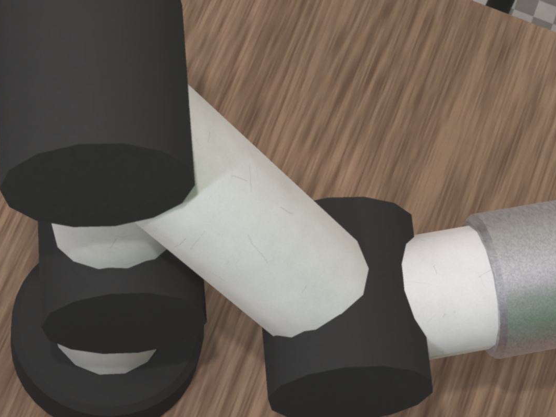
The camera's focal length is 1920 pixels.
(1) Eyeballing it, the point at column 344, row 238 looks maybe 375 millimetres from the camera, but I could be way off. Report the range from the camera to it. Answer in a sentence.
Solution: The depth is 903 millimetres.
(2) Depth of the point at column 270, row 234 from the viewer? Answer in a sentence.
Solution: Its depth is about 857 millimetres.
